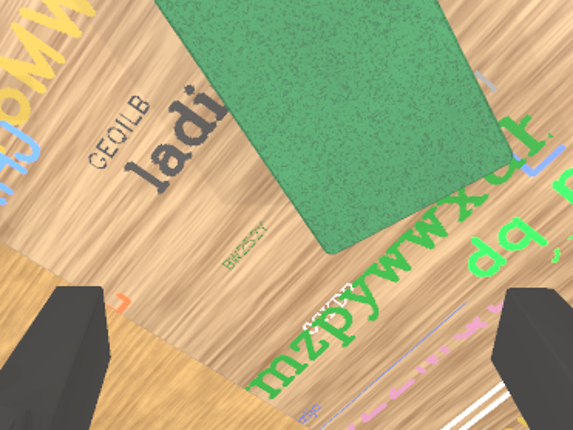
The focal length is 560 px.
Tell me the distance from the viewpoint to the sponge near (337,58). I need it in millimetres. 158mm
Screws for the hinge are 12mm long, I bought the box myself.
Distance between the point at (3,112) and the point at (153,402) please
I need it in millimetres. 1043mm
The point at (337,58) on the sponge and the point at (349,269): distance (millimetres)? 103mm
